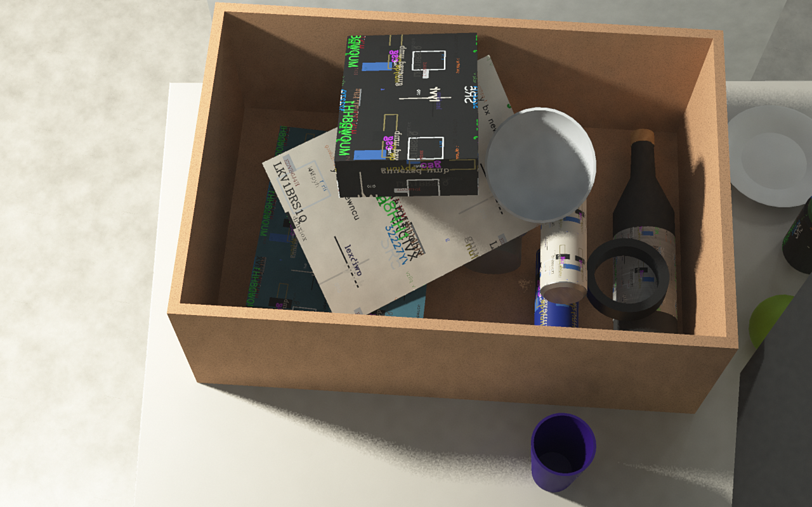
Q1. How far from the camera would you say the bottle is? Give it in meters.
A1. roughly 1.55 metres

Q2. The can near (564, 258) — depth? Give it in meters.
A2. roughly 1.44 metres

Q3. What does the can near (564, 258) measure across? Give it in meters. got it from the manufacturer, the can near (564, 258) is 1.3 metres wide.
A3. 1.3 metres can't be right. It looks like about 0.05 metres.

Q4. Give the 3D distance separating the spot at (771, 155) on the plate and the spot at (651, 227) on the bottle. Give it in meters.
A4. roughly 0.24 metres

